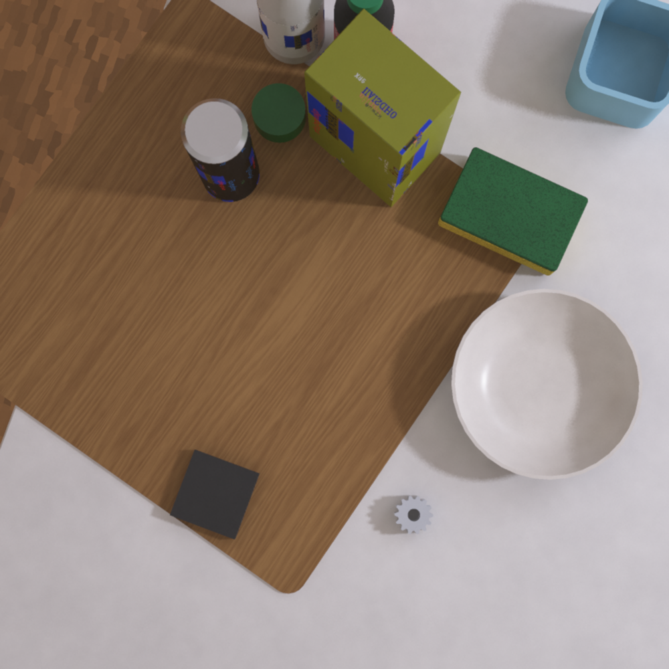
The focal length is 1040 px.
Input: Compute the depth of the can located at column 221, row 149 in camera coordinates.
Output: 812 millimetres
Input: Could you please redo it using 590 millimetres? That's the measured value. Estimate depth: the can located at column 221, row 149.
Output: 590 millimetres
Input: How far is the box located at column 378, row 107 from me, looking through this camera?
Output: 571 millimetres
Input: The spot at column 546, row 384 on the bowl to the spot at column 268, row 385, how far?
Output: 180 millimetres
